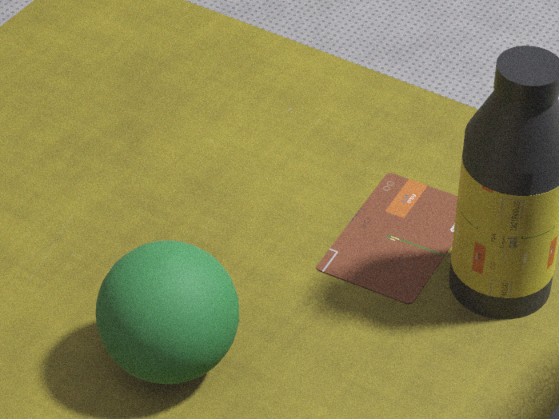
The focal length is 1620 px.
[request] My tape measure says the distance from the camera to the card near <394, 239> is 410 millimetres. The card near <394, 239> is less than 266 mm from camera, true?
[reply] Nope.
